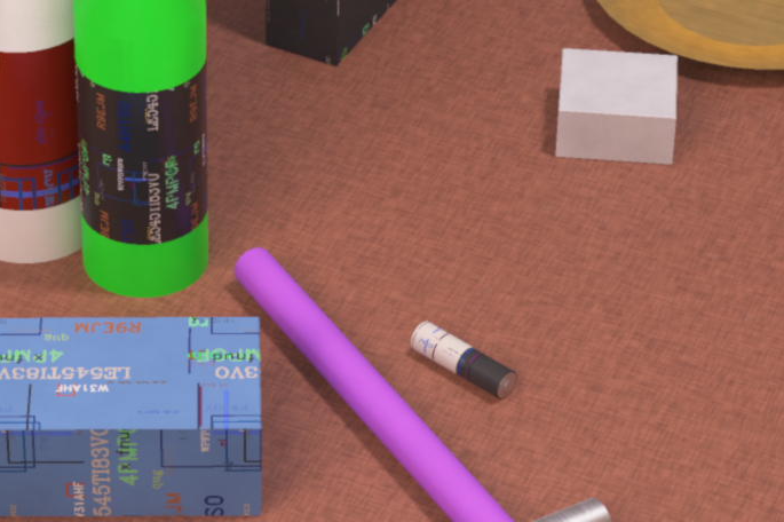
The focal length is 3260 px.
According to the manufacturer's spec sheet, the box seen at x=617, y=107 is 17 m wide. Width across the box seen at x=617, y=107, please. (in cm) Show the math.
17 m can't be right, so I'll go by the picture.
Distance from the camera: about 203.3 cm
Opposite edges: (560, 102), (675, 110)
Size in pixels = sqrt((675 - 560)^2 + (110 - 102)^2) = 115 px
True size = distance from the camera * size in pixels / focal length = 203.3 * 115 / 3260 = 7.2 cm
